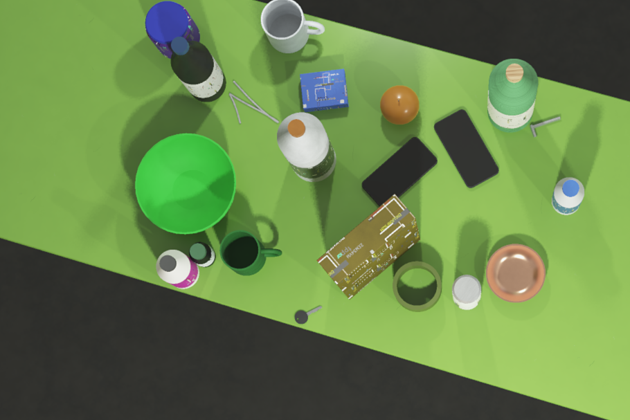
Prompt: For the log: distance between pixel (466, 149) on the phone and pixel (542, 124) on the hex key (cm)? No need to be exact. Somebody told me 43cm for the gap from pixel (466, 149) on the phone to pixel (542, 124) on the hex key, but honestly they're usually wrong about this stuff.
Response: About 15cm apart.

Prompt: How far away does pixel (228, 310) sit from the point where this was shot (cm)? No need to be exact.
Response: Roughly 381cm.

